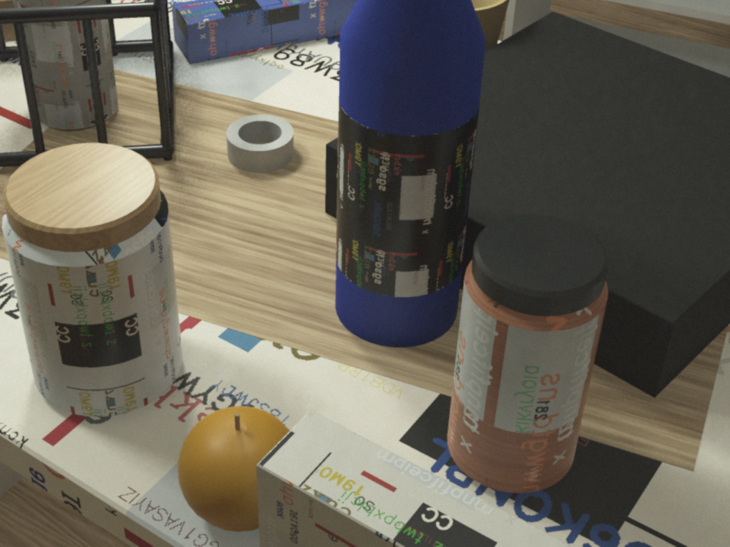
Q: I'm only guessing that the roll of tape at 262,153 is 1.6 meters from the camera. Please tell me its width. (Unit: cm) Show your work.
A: Distance from the camera ≈ 83.1 cm
Edges: (227, 143), (293, 143)
Size in pixels = 293 − 227 = 66 px
Focal length ≈ 1150 px
Real size = distance from the camera × size in pixels / focal length = 83.1 × 66 / 1150 = 4.8 cm
